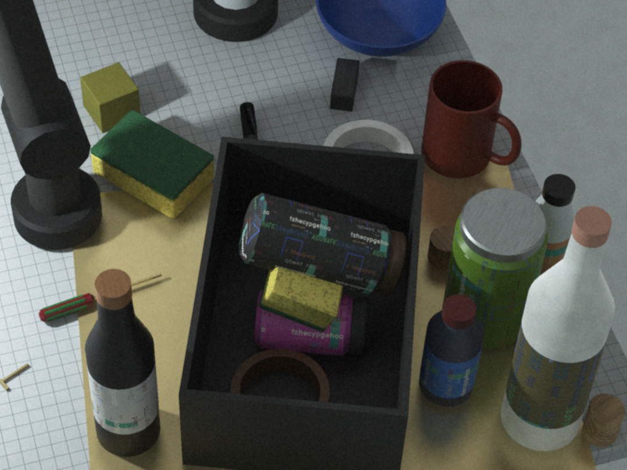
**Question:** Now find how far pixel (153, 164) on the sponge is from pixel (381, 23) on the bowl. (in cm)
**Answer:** 35 centimeters

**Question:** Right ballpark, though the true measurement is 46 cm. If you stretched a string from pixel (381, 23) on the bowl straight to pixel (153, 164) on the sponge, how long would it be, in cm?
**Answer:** 46 centimeters

